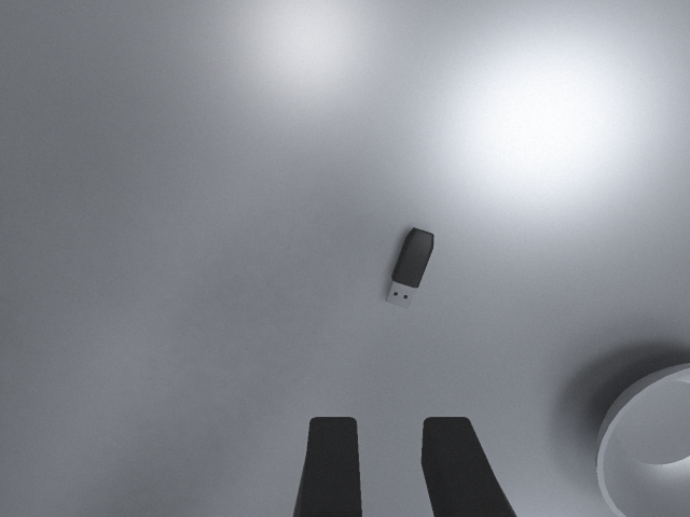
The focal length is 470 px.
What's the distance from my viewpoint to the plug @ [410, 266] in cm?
Approximately 23.1 centimeters

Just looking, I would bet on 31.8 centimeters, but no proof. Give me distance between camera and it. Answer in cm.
Approximately 23.1 centimeters

